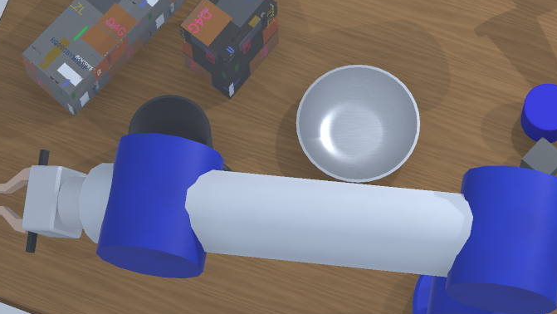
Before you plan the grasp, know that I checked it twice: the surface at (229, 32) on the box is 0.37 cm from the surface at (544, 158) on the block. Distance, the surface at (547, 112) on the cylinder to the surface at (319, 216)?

That's roughly 0.41 m.

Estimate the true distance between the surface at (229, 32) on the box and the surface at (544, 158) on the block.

Roughly 0.37 m. The 0.37 cm figure must have the wrong number or unit.

